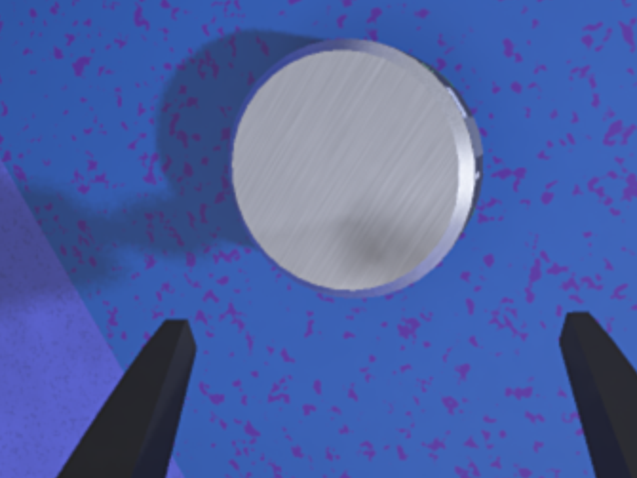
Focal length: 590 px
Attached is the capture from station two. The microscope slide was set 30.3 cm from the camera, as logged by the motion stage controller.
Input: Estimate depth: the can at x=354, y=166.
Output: 18.5 cm
